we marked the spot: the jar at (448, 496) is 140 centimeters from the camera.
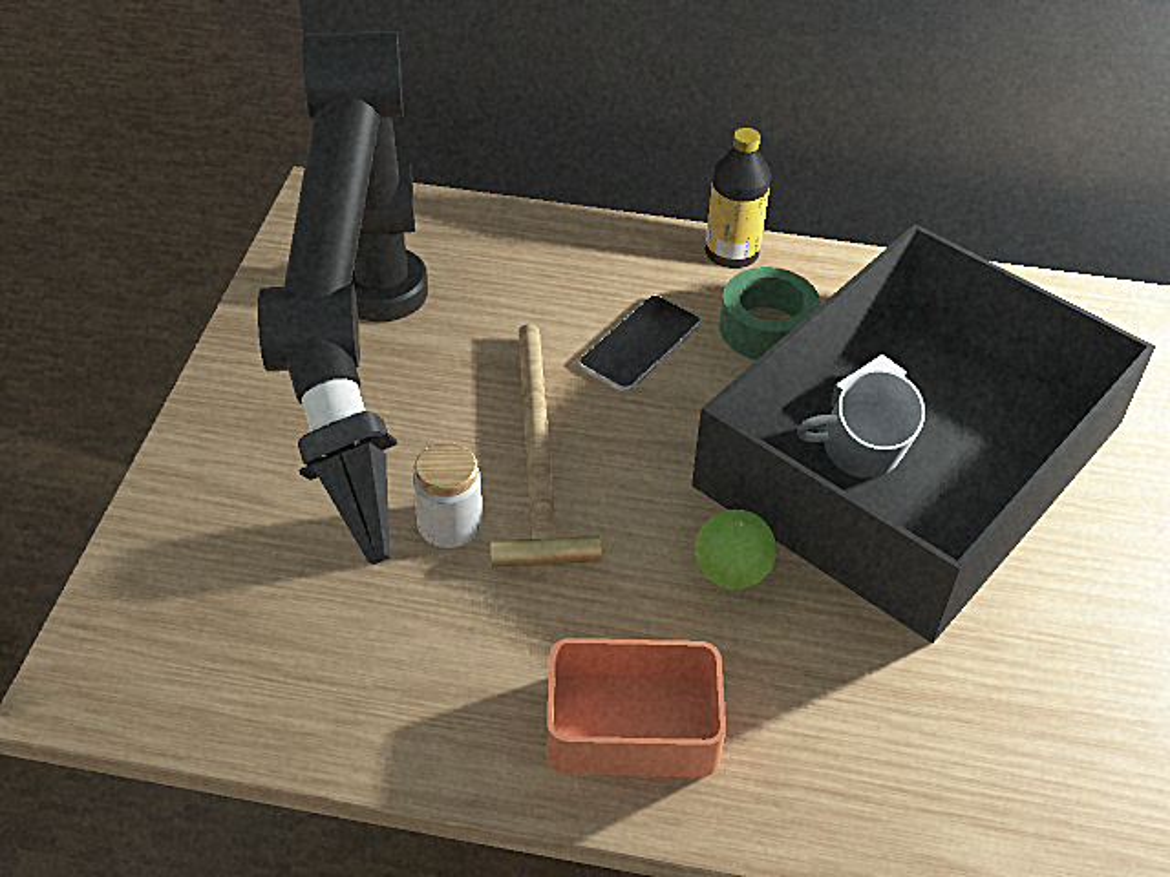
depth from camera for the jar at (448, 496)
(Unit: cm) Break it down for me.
Distance from the camera = 140.0 cm (your figure)
Answer: 140.0 cm
